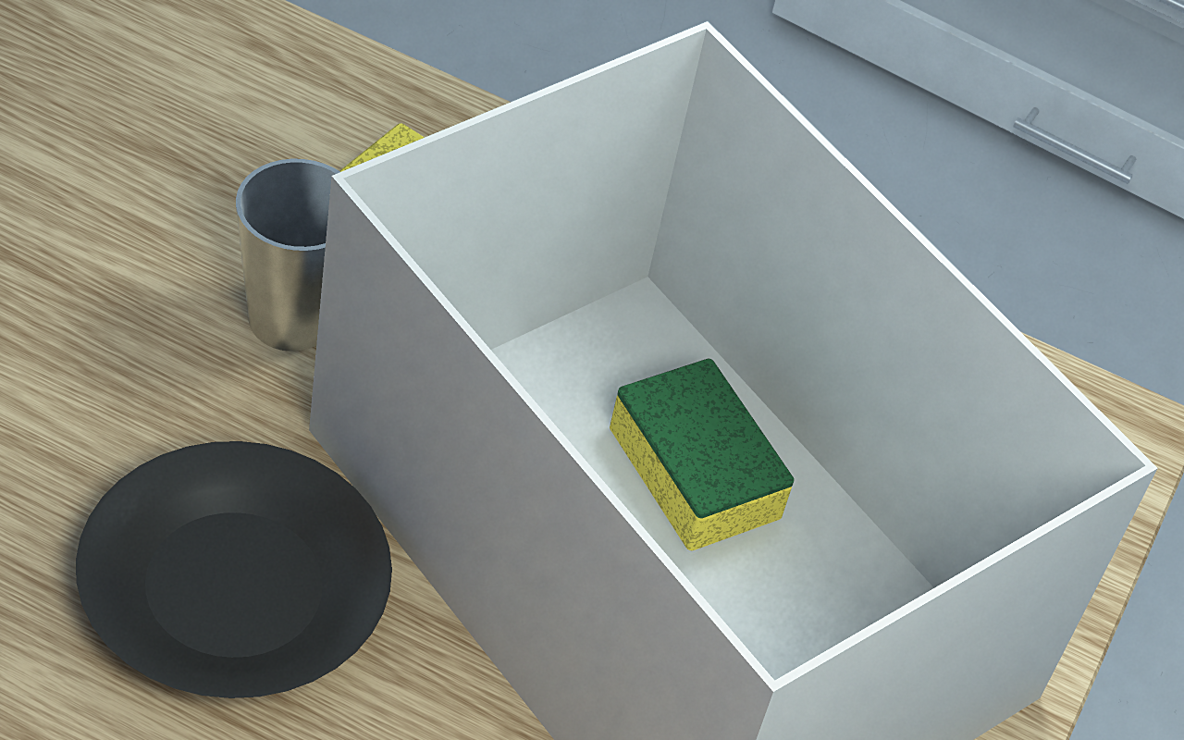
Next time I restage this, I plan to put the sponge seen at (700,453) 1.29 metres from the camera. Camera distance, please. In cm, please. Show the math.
Real span ~ 11.0 cm
Opposite edges: (652, 377), (750, 529)
Apparent span = sqrt((750 - 652)**2 + (529 - 377)**2) = 181 px
Focal length ~ 2510 px
Distance from the camera = focal length * real span / apparent span = 2510 * 11.0 / 181 = 152.5 cm
